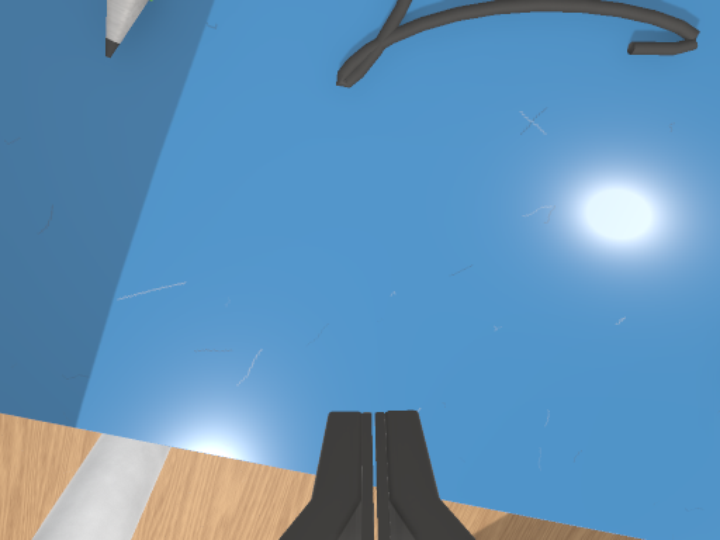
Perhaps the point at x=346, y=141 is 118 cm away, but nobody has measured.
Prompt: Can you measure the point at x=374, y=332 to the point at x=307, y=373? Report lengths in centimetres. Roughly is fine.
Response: About 4 cm.

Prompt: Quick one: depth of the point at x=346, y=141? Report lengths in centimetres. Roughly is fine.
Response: About 21 cm.

